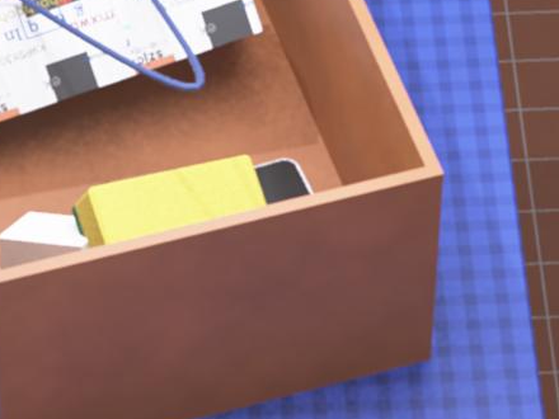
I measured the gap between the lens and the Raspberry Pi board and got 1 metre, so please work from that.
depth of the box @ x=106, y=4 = 2.1 metres
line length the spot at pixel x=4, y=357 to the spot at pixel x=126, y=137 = 0.3 metres
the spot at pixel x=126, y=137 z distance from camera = 2.2 metres
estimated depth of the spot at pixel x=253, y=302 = 2 metres
